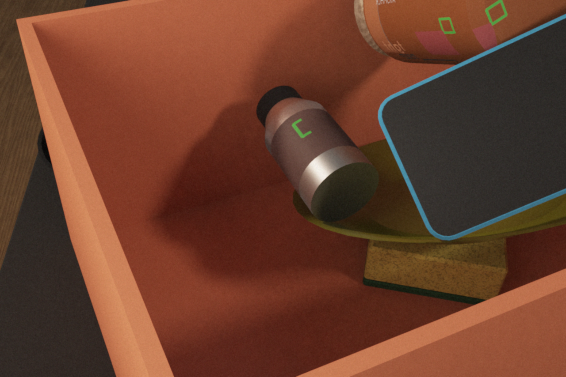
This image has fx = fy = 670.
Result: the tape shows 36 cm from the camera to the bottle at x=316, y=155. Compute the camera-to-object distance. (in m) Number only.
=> 0.36
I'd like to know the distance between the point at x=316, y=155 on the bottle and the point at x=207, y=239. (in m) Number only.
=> 0.141
